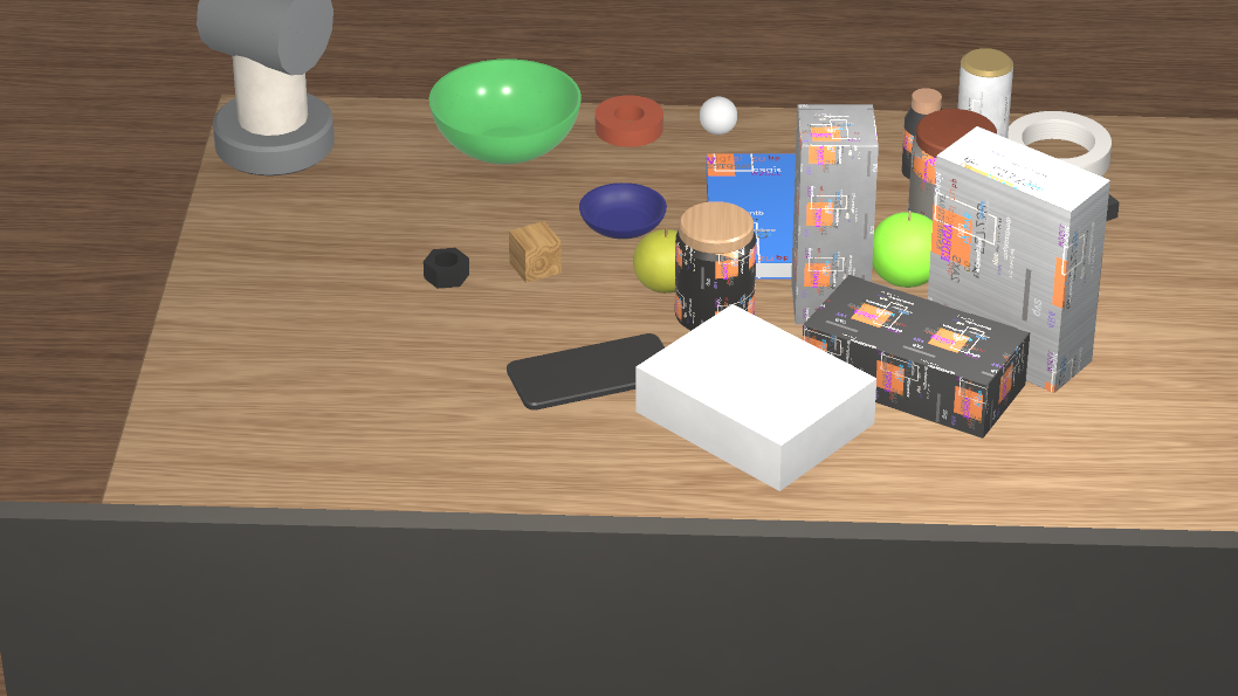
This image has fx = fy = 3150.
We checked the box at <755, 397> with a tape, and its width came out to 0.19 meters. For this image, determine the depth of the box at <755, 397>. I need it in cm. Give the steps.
Real size = 19.0 cm, as given
Edge pixels: (667, 346), (844, 444)
Apparent size = sqrt((844 - 667)^2 + (444 - 346)^2) = 202 px
Depth = focal length * real size / apparent size = 3150 * 19.0 / 202 = 296.3 cm
